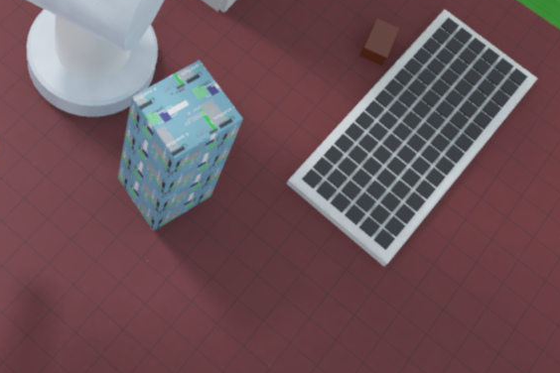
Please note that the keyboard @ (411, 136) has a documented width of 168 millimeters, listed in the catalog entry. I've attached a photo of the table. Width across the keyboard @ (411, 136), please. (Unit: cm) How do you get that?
Physical size = 16.8 cm (from the question)
No estimate is needed, so the answer is 16.8 cm.
